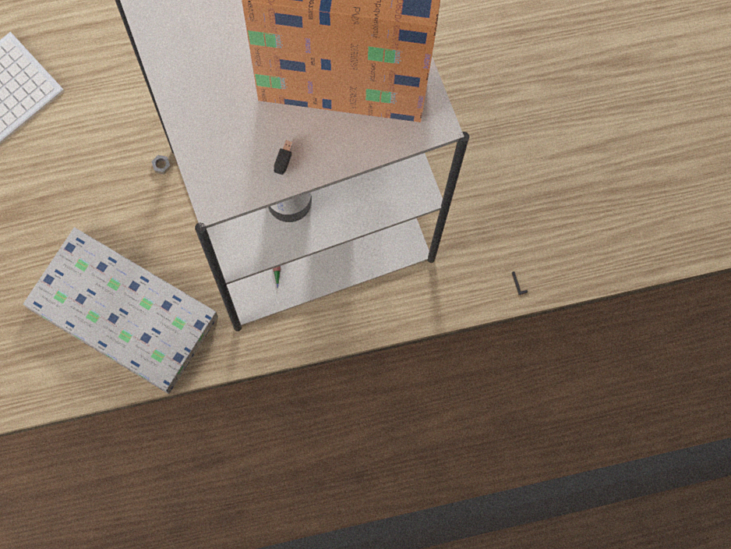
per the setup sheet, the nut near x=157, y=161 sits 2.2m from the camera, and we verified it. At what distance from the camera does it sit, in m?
2.2m
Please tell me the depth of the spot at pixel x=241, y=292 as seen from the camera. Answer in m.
2.15m
